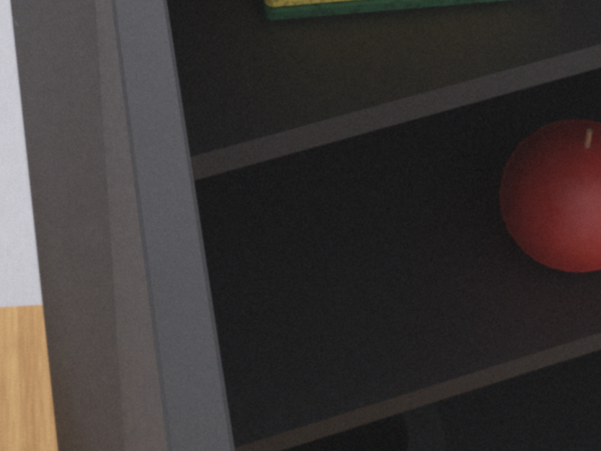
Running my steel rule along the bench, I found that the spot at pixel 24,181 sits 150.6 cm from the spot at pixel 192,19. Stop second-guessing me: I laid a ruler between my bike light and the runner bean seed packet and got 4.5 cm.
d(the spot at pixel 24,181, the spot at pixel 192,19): 150.6 cm
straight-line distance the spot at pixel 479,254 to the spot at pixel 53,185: 20.6 cm
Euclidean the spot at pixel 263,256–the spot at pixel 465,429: 22.3 cm
